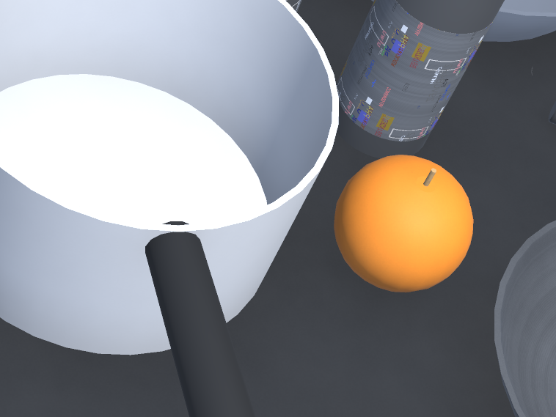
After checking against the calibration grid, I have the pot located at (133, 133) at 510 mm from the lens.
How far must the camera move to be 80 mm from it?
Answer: 430 mm
